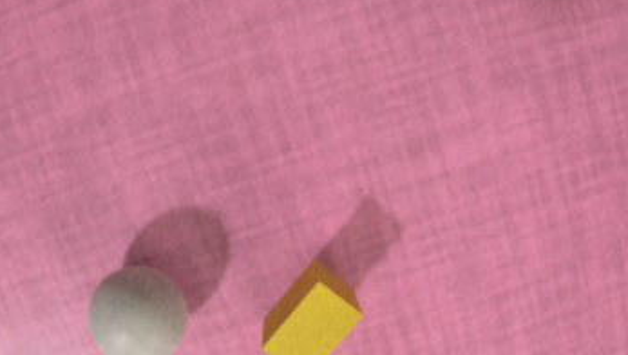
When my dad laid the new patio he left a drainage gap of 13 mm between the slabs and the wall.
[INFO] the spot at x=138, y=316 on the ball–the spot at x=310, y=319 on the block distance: 63 mm
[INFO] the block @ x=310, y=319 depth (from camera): 226 mm
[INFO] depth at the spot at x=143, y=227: 252 mm
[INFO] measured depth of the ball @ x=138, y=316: 218 mm
